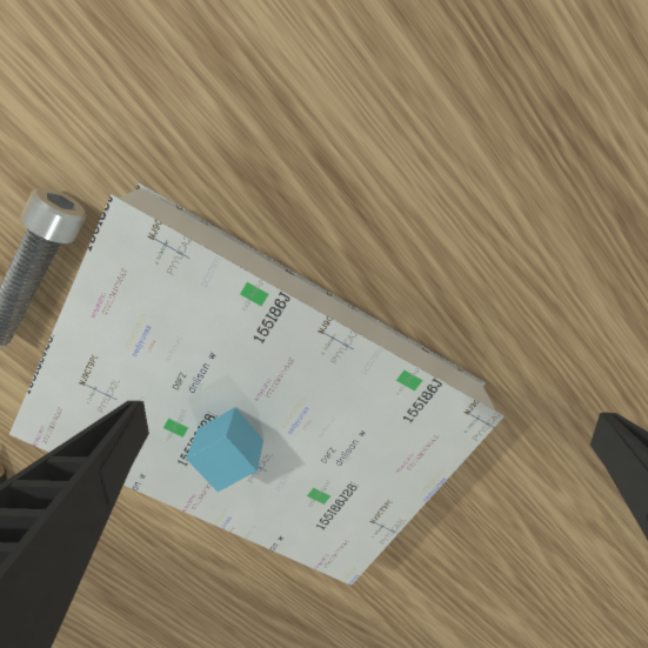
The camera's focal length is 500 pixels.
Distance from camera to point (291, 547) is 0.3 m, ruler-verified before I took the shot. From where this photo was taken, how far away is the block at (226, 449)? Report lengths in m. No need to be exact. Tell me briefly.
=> 0.24 m from the camera.
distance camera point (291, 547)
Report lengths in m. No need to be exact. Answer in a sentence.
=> The camera is 0.3 m from point (291, 547).
